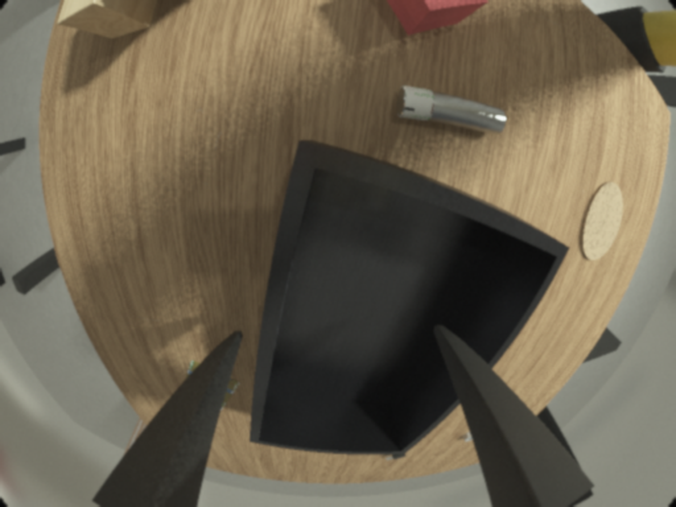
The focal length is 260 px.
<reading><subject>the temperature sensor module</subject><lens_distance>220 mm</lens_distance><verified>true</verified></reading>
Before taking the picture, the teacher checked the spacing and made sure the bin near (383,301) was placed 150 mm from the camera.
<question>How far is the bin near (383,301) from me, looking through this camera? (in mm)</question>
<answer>150</answer>
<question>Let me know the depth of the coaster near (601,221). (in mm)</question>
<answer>131</answer>
